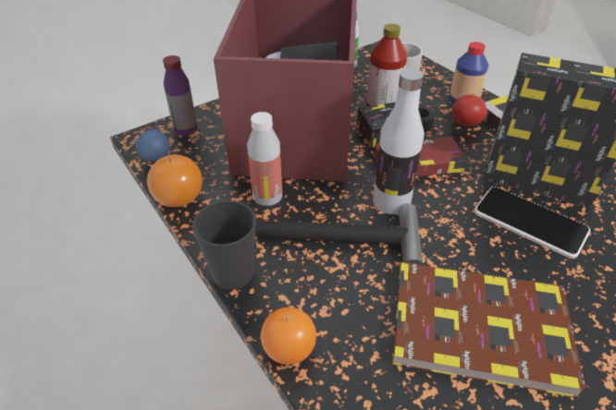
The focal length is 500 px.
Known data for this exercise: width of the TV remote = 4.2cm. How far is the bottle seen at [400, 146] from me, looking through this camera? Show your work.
Physical span ≈ 5.9 cm
Edges: (380, 138), (422, 143)
Span in the image = √((422 − 380)² + (143 − 138)²) = 42 px
Depth = focal length × physical span / span in the image = 500 × 5.9 / 42 = 70.2 cm
